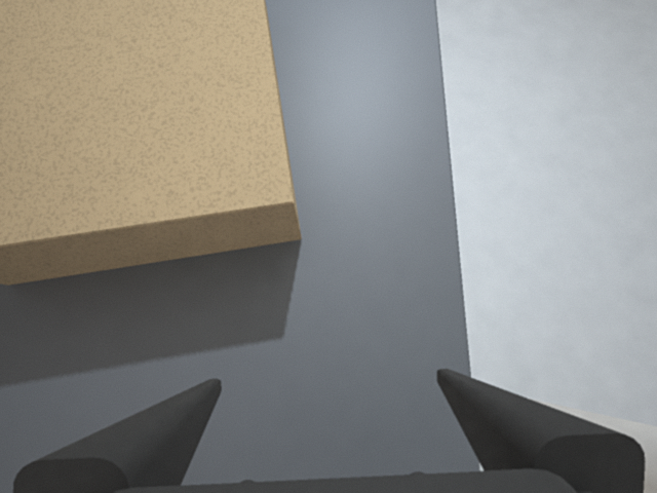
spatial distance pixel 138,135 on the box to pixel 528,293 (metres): 0.93
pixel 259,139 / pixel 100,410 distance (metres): 0.17
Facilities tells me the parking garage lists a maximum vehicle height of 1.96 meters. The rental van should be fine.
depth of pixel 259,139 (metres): 0.17
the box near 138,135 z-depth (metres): 0.17
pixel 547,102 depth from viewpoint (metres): 1.03
